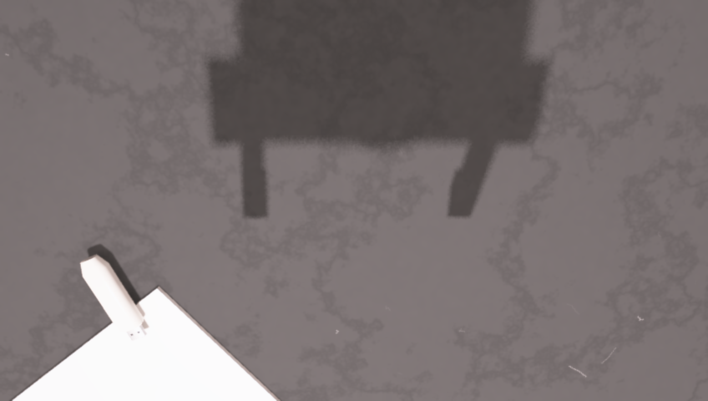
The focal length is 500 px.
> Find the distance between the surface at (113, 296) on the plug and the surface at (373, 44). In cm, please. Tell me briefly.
Somewhere around 16.3 centimeters.
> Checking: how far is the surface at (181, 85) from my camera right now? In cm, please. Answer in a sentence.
I'd say 20.7 centimeters.
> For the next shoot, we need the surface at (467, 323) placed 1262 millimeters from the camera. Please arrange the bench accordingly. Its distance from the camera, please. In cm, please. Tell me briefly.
Depth: 25.2 centimeters.
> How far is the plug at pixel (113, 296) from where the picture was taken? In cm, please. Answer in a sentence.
I'd say 22.8 centimeters.
